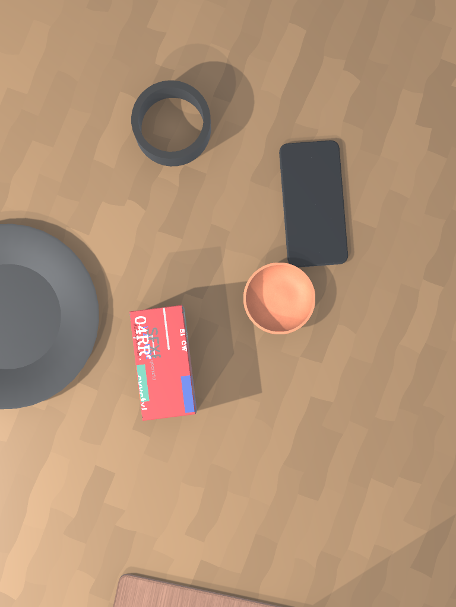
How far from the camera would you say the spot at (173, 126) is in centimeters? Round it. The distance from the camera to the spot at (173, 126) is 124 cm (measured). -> 124 cm
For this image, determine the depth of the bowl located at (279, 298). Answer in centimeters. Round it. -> About 123 cm
